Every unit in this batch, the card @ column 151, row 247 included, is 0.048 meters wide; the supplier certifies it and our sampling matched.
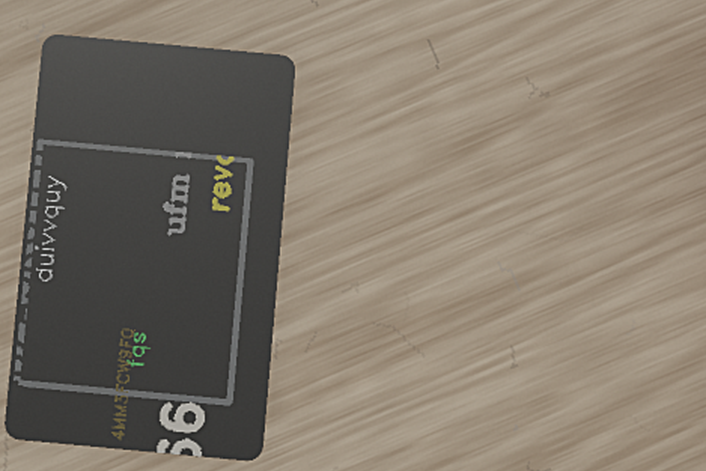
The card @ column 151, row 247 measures 0.048 meters across.
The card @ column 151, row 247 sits 0.62 meters from the camera.
